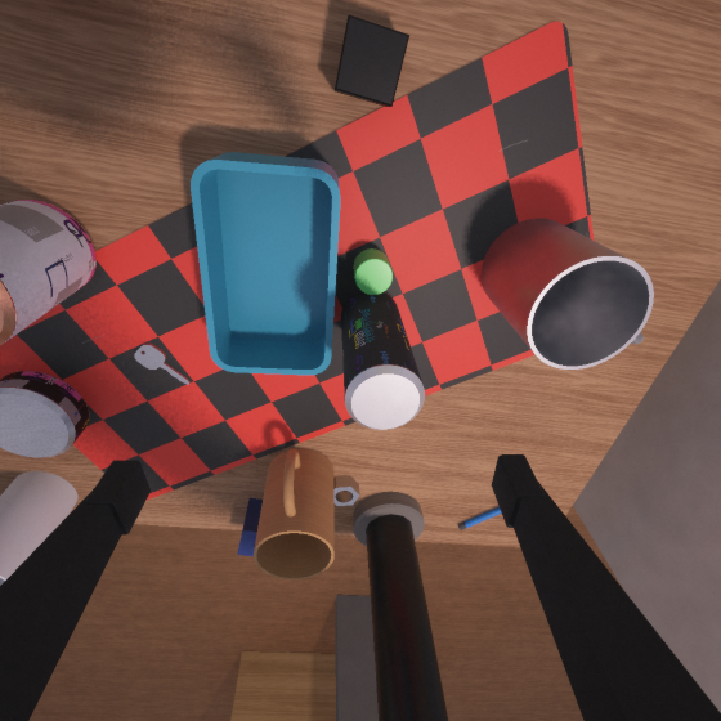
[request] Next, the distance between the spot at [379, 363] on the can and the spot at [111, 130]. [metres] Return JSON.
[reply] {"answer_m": 0.256}
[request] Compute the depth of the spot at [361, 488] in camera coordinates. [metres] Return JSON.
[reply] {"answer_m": 0.507}
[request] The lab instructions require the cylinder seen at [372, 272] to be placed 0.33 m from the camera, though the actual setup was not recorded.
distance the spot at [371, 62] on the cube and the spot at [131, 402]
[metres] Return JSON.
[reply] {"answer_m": 0.367}
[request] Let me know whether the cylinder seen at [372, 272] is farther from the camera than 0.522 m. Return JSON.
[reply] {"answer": false}
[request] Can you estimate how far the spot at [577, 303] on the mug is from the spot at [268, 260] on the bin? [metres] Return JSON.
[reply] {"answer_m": 0.264}
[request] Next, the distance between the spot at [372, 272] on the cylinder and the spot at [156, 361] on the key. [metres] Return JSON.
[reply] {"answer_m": 0.223}
